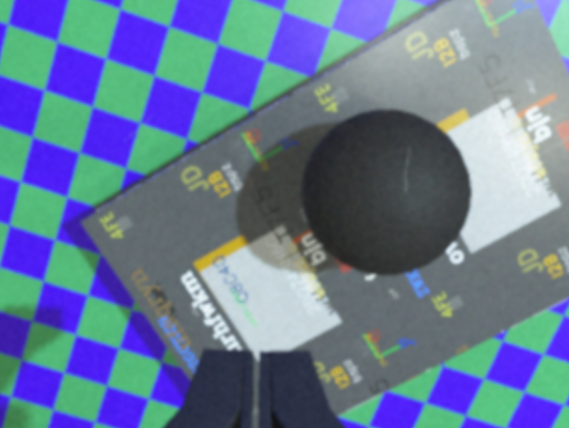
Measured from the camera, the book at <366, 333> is 25.9 cm away.
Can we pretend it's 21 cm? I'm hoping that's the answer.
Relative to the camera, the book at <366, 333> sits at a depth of 25.9 cm.
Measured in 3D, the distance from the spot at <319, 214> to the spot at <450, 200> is 4 cm.
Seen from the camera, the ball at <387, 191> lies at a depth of 18.4 cm.
